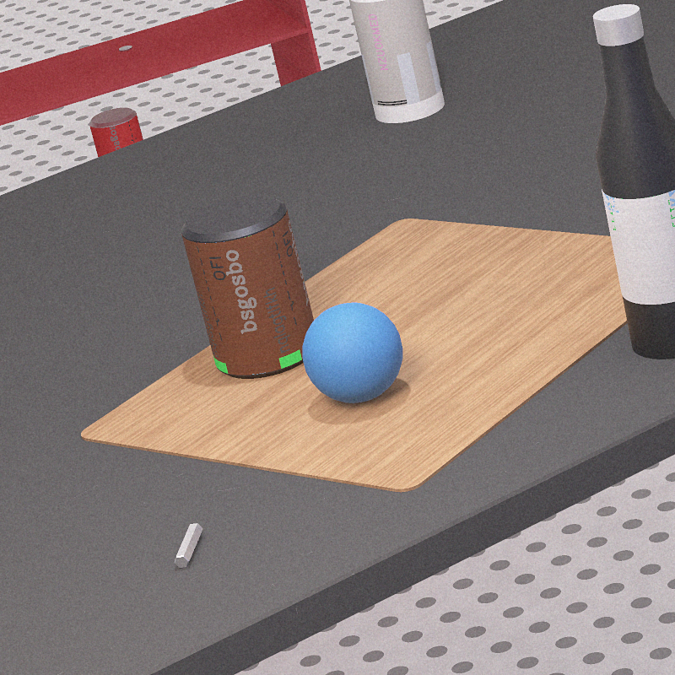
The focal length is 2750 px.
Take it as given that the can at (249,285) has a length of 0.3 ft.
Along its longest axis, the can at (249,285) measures 0.3 ft.
